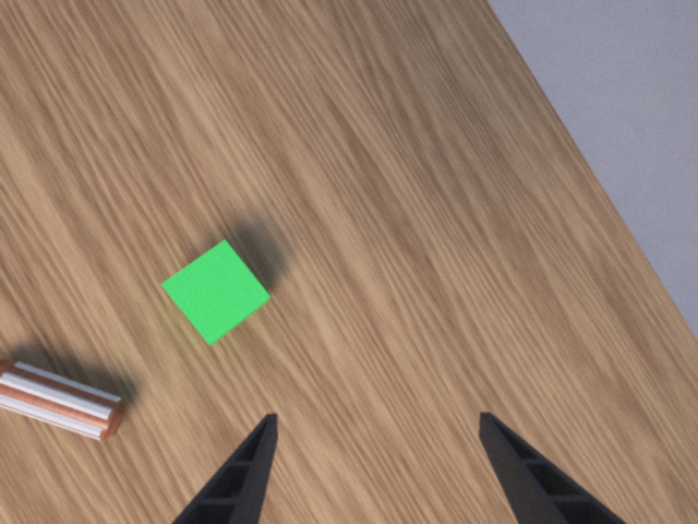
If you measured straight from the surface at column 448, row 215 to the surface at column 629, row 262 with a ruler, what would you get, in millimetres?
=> 155mm
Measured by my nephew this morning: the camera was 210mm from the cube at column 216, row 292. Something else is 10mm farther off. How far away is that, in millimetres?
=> 220mm
